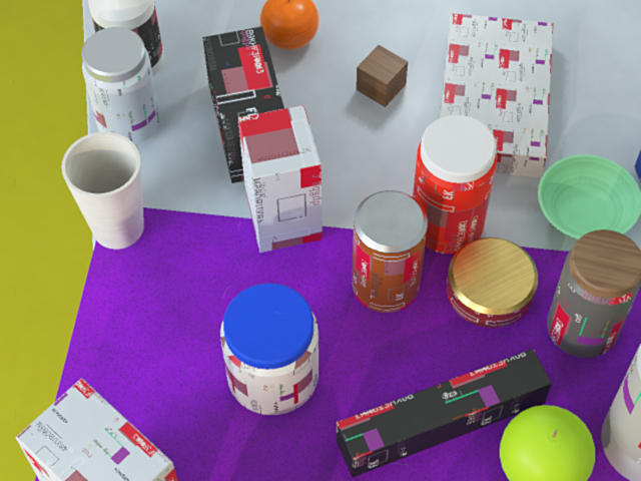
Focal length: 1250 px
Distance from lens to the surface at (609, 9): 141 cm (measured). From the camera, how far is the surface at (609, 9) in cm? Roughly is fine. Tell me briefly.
141 cm.
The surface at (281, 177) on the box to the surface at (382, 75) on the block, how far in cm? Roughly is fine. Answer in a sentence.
I get 23 cm.
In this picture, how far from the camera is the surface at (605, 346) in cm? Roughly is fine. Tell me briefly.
116 cm.
